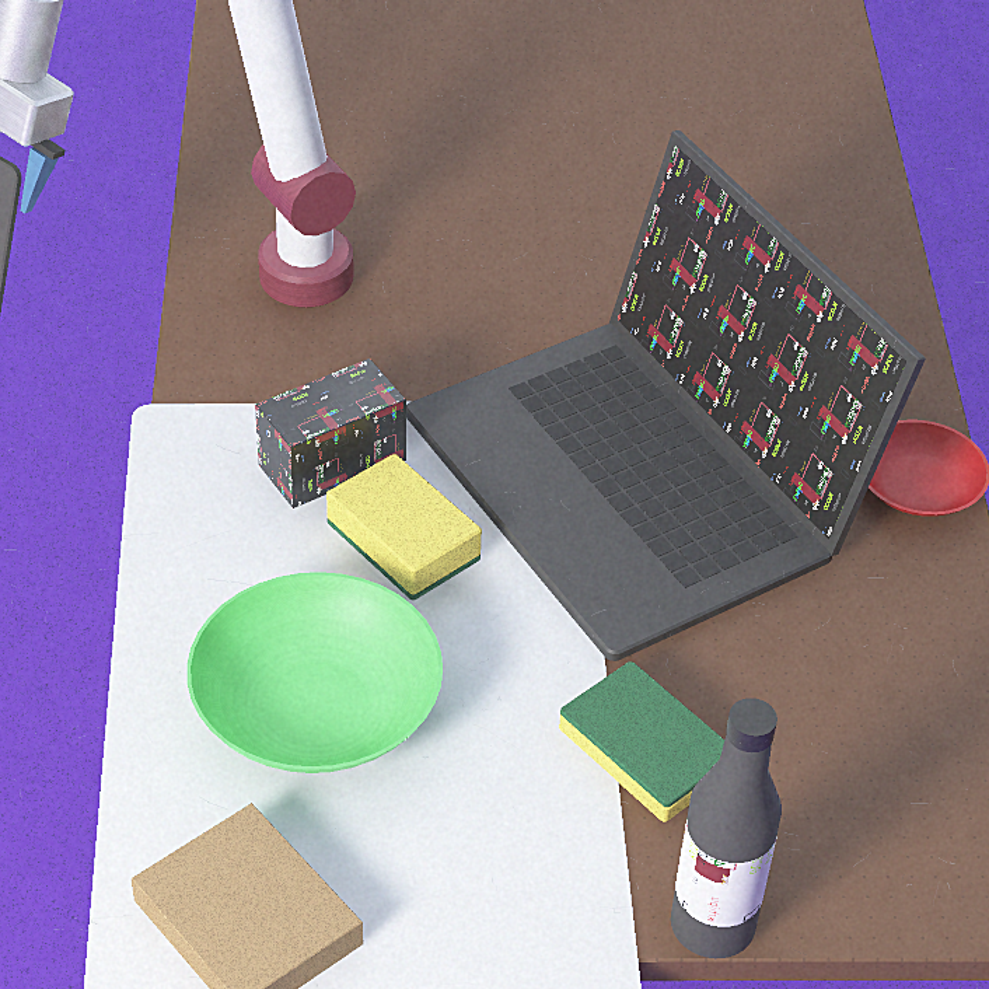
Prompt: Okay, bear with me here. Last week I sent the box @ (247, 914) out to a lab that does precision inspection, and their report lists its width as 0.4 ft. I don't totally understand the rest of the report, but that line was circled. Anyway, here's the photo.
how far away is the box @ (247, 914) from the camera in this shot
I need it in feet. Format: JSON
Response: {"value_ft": 4.6}

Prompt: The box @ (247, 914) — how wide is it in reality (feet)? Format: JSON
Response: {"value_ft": 0.4}

